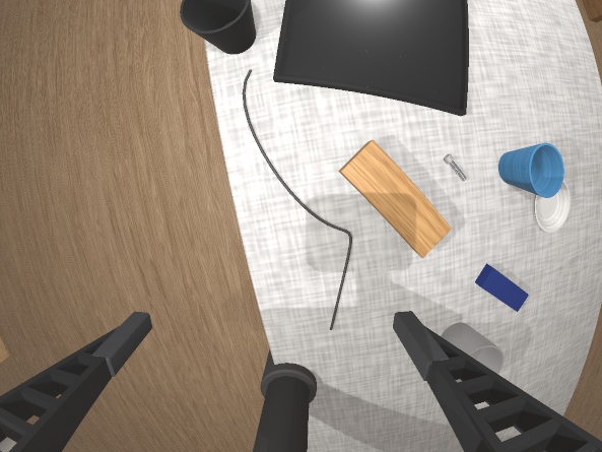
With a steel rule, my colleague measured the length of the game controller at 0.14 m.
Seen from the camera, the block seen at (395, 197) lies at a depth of 0.33 m.
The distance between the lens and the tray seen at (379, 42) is 0.33 m.
